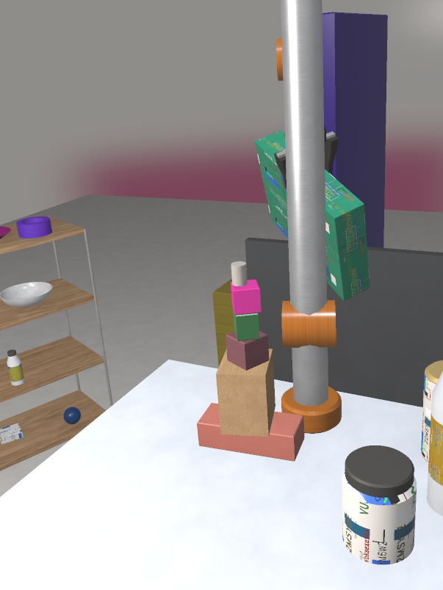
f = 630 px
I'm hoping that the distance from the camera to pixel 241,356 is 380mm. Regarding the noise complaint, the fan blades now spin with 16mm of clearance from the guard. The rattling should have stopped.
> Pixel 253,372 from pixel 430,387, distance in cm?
~21.1 centimeters.
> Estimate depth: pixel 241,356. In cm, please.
~77.7 centimeters.
